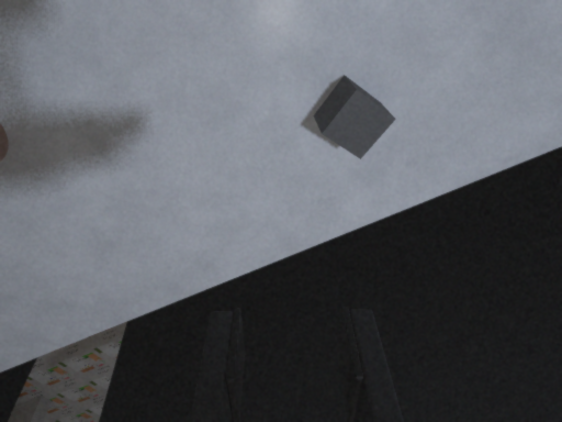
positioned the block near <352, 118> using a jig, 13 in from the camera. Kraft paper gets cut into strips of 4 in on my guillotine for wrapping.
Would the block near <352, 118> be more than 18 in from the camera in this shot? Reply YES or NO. NO.
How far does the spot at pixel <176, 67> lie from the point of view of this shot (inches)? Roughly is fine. About 13 in.
